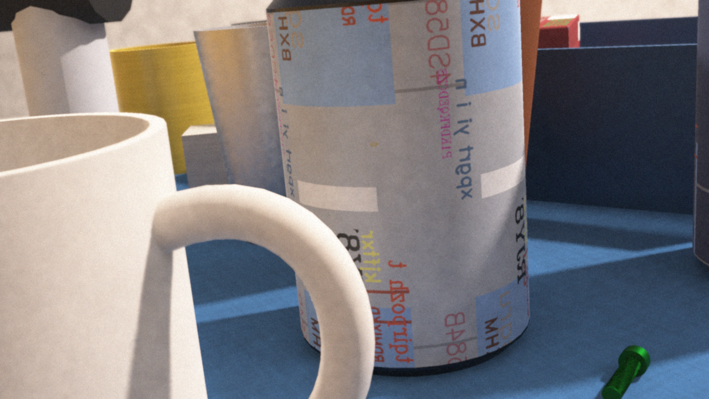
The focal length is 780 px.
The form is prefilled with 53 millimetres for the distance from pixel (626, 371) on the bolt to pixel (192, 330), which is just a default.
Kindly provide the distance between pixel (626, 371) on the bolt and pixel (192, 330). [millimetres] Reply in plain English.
My estimate is 117 millimetres.
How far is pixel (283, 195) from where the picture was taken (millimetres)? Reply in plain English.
348 millimetres or so.
